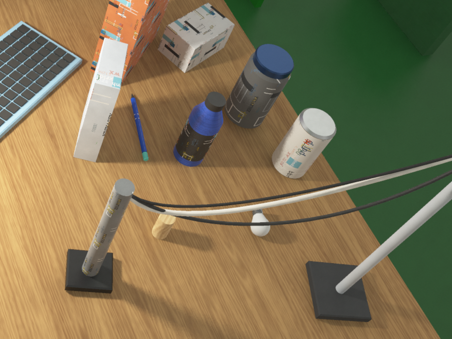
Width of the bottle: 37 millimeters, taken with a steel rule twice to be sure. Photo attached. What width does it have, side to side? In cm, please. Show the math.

Physical size: about 3.7 cm (as stated)
Answer: 3.7 cm
